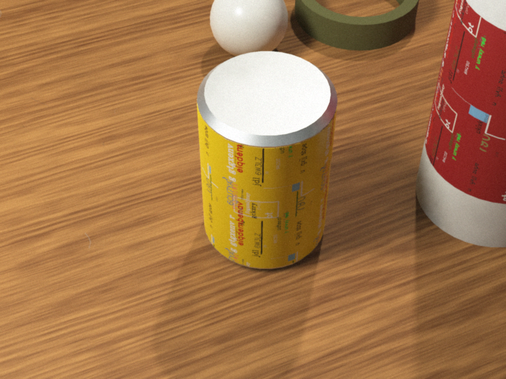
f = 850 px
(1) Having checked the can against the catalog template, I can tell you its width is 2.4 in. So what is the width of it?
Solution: 2.4 in.
